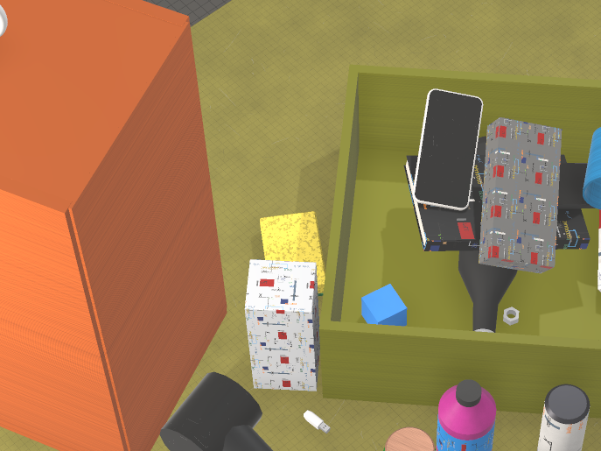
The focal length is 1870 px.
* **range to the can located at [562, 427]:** 2.2 m
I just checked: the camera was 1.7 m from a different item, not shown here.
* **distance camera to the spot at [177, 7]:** 3.9 m
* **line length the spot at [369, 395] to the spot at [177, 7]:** 1.8 m
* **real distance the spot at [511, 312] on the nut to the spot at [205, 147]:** 0.5 m
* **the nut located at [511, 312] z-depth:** 2.4 m
